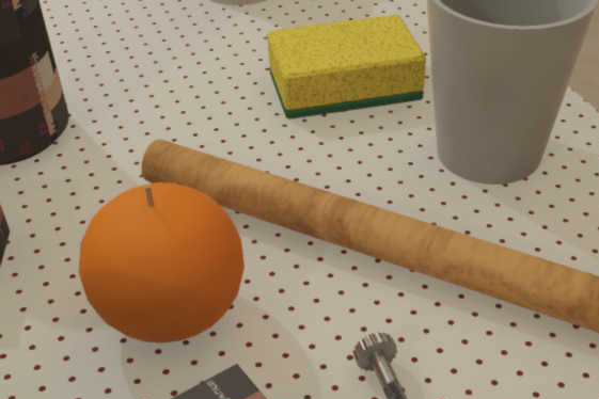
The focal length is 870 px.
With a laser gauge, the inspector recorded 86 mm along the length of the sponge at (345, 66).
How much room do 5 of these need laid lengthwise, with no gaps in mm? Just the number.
430
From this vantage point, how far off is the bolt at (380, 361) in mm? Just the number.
337
